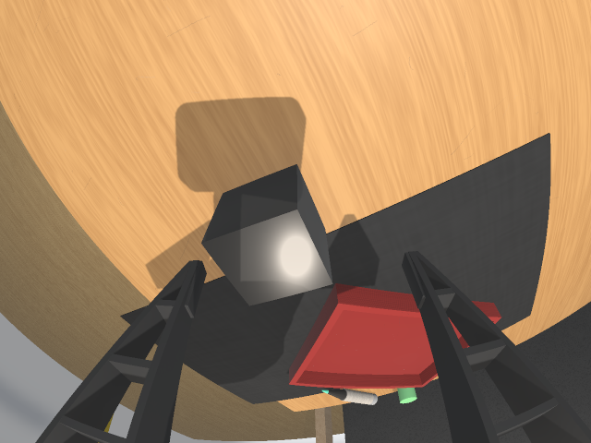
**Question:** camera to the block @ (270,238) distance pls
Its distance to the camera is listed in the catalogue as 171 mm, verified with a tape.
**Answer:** 171 mm.

